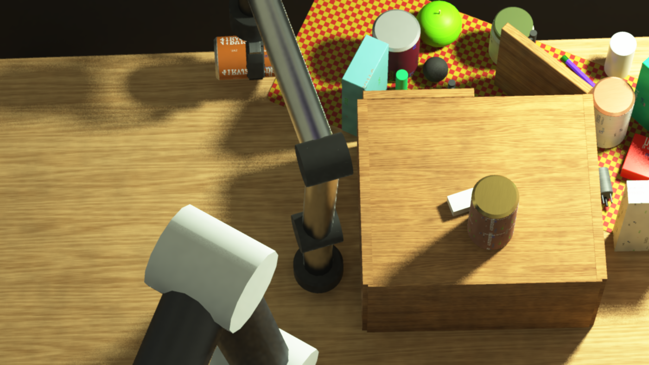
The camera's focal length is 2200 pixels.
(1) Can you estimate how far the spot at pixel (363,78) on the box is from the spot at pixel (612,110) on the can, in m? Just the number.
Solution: 0.38
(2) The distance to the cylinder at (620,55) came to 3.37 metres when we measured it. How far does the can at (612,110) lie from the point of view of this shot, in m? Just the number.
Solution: 3.29
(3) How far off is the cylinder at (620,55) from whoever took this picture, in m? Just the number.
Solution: 3.37
